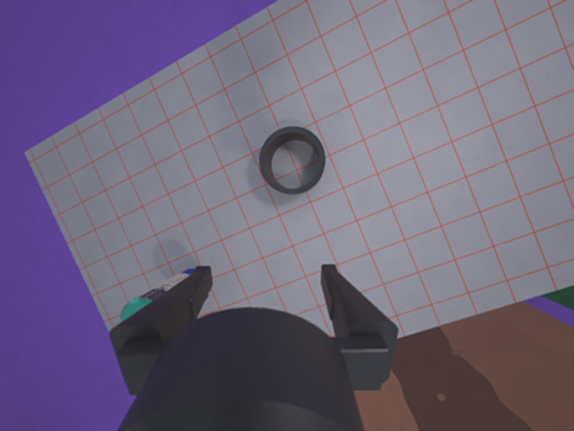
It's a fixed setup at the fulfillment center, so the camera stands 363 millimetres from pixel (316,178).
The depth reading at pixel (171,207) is 463 millimetres.
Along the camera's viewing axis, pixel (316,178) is 363 millimetres out.
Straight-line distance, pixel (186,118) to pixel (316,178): 286 millimetres.
